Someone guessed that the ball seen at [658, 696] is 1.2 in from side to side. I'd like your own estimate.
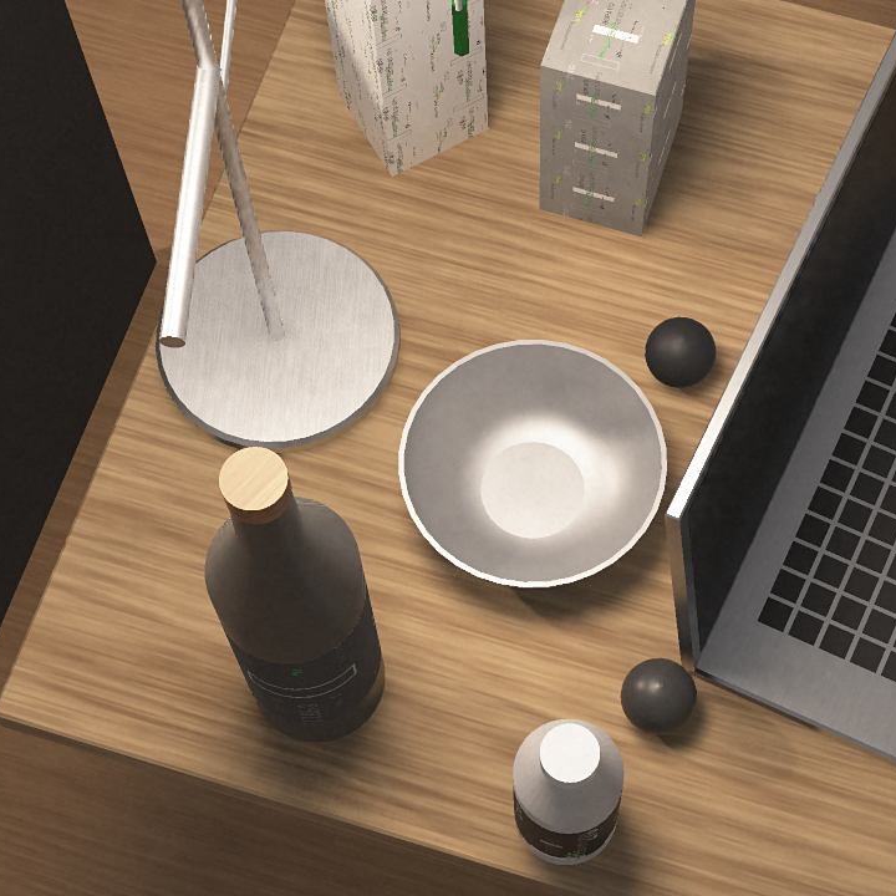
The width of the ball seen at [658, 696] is 1.6 in.
